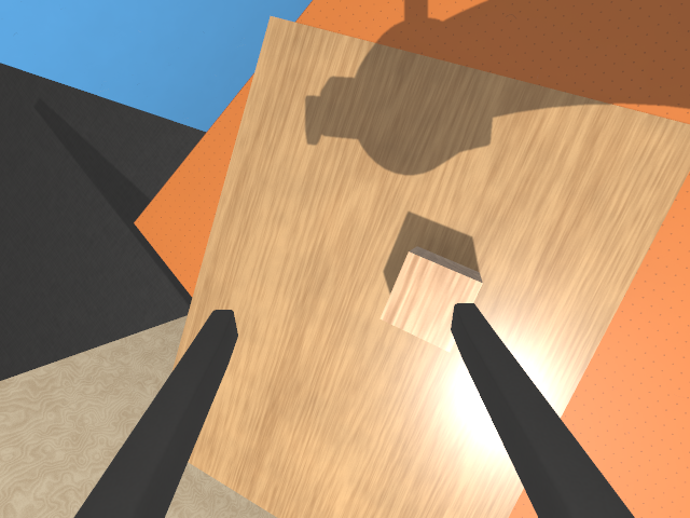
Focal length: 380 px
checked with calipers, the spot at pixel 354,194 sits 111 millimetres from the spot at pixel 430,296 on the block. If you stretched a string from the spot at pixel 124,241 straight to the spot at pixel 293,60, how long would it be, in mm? 1062 millimetres
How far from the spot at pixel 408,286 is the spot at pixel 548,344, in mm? 120 millimetres
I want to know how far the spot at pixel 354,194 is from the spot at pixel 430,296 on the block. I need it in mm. 111 millimetres
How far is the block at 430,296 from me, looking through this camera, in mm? 257 millimetres
